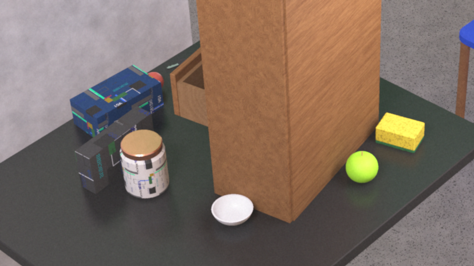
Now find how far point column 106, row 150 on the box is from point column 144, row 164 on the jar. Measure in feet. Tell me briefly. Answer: approx 0.3 feet
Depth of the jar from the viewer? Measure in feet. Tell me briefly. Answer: I'd say 7.6 feet.
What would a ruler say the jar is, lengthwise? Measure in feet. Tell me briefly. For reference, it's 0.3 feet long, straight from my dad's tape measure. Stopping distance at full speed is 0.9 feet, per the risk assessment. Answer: No need to estimate: it's 0.3 feet.
